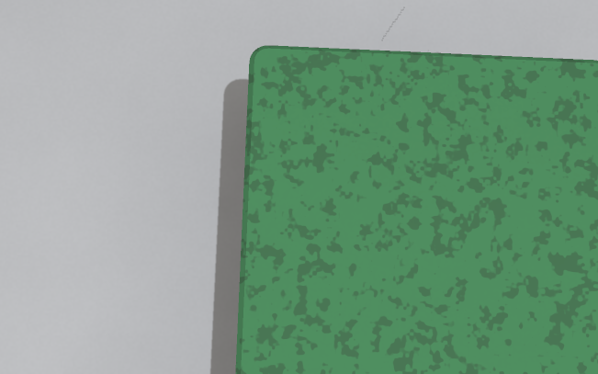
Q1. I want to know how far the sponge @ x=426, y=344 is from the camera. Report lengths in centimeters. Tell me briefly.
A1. Depth: 22 cm.

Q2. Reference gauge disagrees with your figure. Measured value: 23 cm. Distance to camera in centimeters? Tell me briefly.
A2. From what you told me, 23 cm.

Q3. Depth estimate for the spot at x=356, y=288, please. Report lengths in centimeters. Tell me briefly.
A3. 23 cm.

